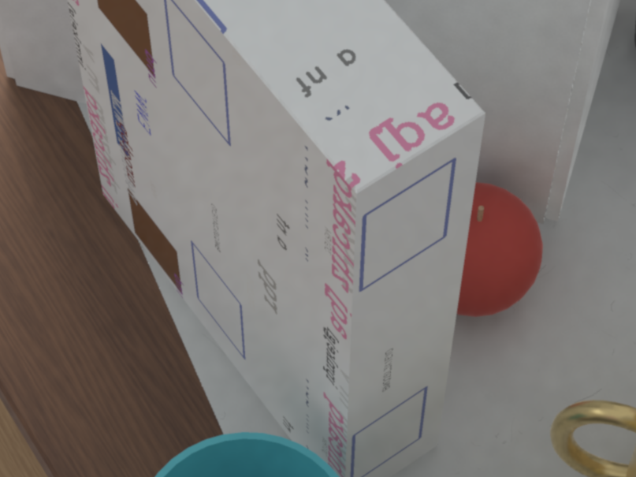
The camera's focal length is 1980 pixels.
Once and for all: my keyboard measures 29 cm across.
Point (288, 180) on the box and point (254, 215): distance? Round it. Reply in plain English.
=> Roughly 6 cm in a straight line.
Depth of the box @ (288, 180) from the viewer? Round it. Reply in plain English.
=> Estimated at 70 cm.
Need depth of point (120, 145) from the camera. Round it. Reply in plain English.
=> Its depth is about 88 cm.
